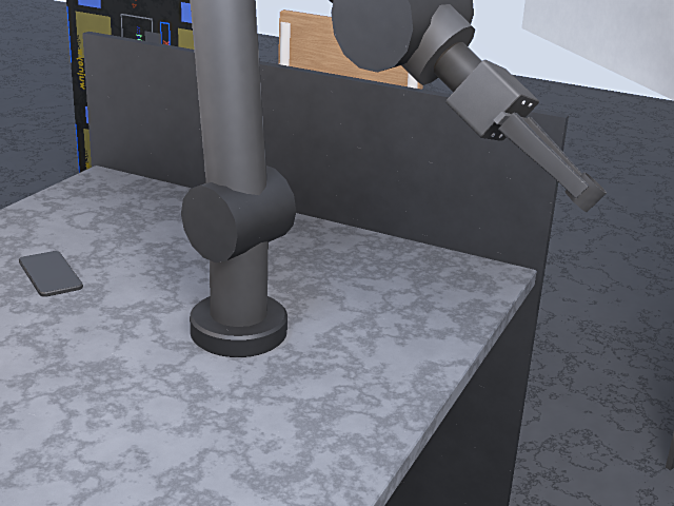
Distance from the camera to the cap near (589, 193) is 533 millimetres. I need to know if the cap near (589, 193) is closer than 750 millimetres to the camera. Yes
